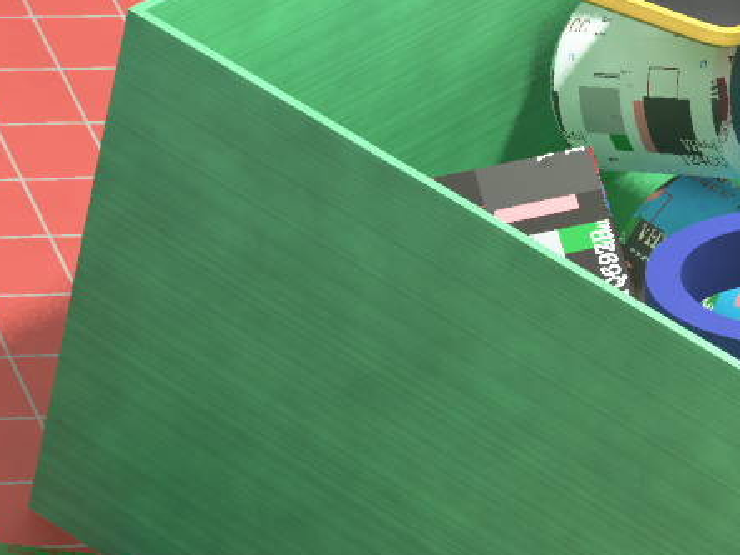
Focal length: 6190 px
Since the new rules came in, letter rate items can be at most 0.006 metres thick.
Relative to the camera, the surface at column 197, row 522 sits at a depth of 2.25 metres.
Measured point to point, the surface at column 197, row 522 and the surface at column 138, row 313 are 0.08 metres apart.
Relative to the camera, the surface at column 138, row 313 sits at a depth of 2.23 metres.
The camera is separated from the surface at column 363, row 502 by 2.19 metres.
